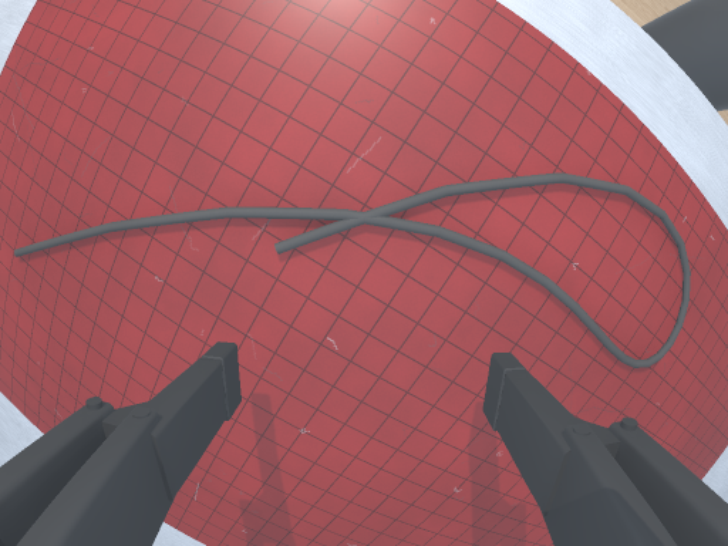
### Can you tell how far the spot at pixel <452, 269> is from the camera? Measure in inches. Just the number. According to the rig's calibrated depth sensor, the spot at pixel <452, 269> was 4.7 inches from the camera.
4.7

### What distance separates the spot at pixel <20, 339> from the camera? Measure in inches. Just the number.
5

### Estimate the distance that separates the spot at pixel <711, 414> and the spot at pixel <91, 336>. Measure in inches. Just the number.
12.1

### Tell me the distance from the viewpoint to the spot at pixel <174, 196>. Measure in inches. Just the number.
4.5

